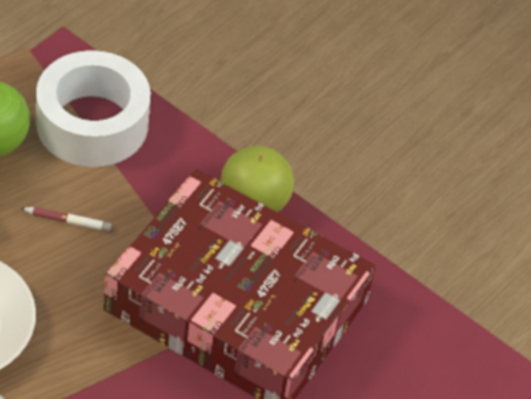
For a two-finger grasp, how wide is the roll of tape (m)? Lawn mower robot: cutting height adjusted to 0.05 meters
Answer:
0.11
